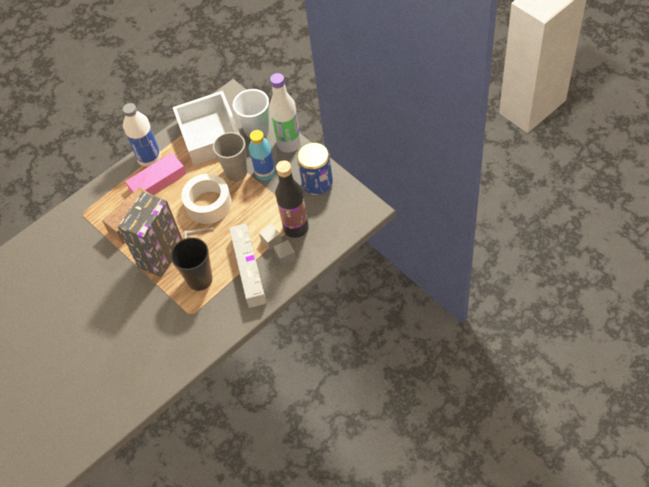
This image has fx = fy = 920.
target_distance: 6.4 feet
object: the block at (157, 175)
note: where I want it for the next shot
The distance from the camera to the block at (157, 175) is 7.2 feet.
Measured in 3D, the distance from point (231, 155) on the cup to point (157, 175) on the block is 0.6 feet.
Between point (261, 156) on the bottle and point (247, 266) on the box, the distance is 0.9 feet.
